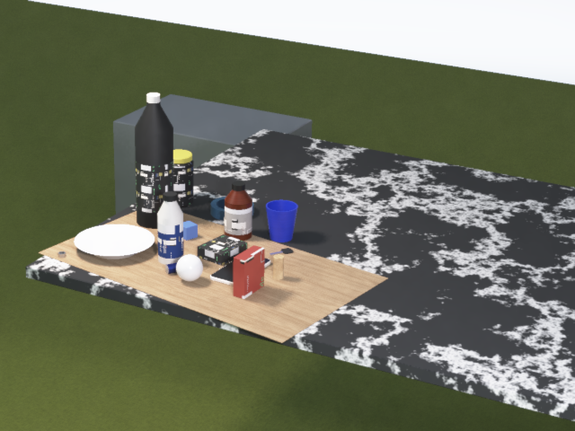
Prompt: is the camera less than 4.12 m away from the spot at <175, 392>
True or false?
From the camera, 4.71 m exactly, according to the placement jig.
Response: false

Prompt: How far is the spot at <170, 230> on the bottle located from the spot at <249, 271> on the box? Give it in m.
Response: around 0.27 m

